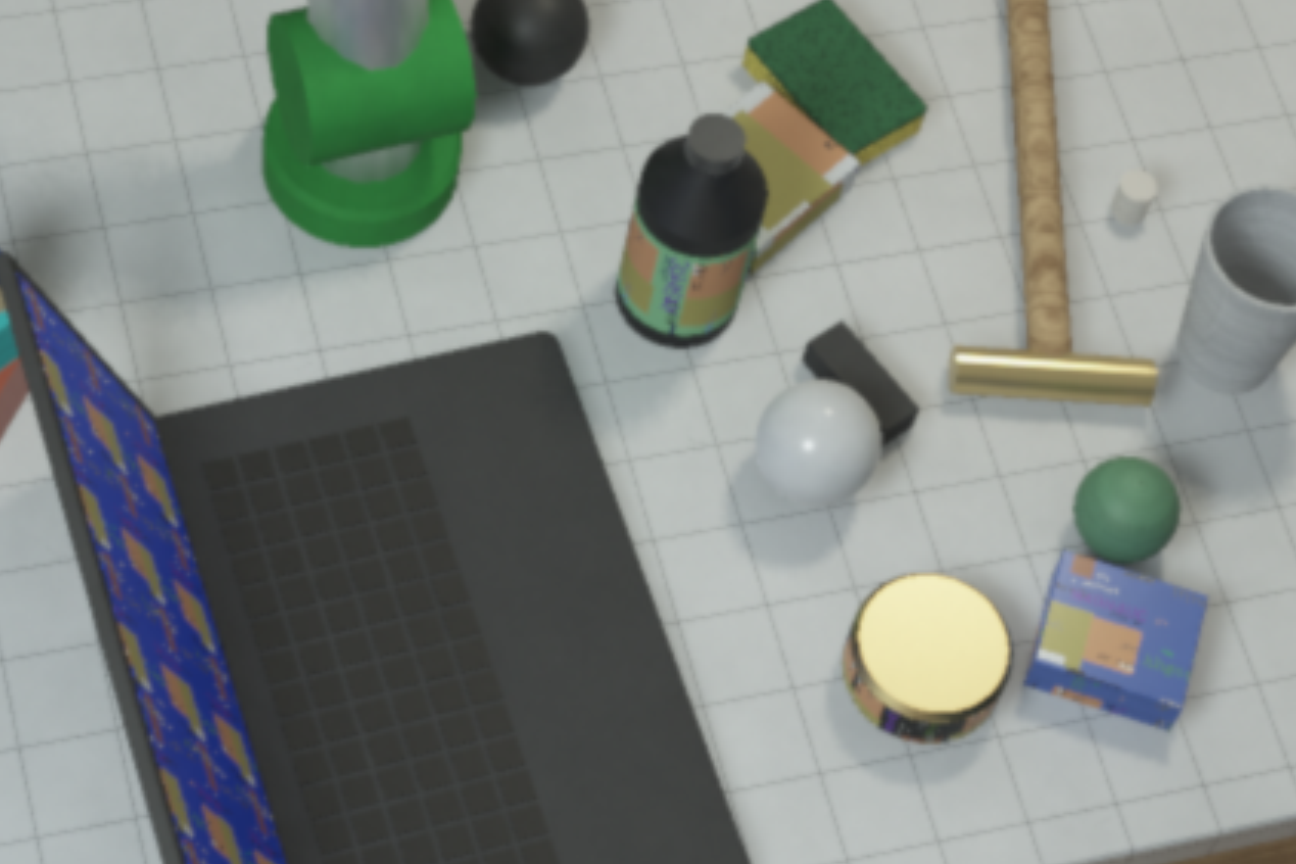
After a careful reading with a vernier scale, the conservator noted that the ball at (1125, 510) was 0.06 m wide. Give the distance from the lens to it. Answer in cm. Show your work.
True size = 6.0 cm (your figure)
Opposite edges: (1073, 510), (1178, 510)
Size in pixels = 1178 - 1073 = 105 px
Focal length ≈ 3640 px
Depth = focal length · true size / size in pixels = 3640 · 6.0 / 105 = 208.0 cm
